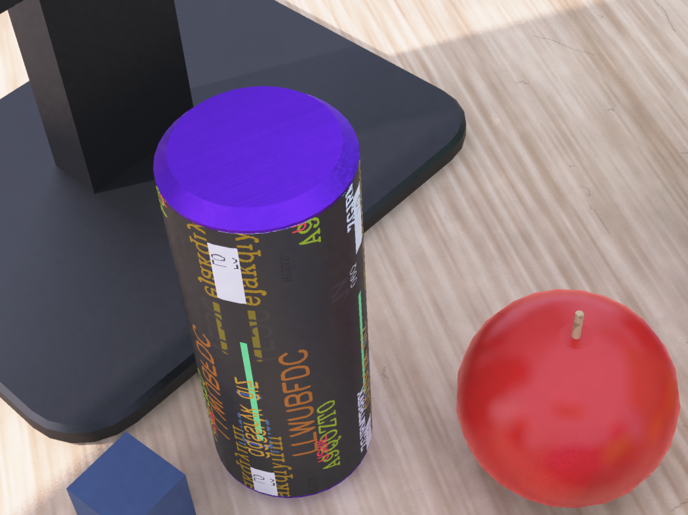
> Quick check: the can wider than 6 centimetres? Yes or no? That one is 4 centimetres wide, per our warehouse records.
No.
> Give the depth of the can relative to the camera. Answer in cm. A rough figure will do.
23 centimetres from the camera.
